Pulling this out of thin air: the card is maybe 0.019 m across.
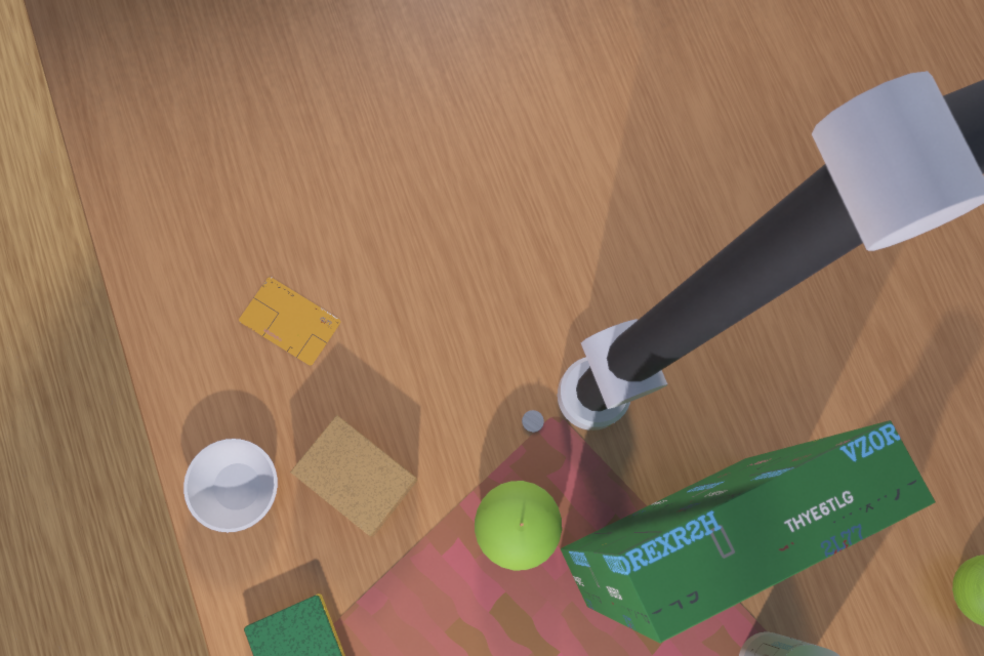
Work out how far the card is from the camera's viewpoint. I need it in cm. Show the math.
Real size ≈ 5.3 cm
Edges: (275, 344), (304, 298)
Size in the image = √((304 − 275)² + (344 − 298)²) = 54 px
Focal length ≈ 940 px
Distance = focal length × real size / size in the image = 940 × 5.3 / 54 = 92.3 cm
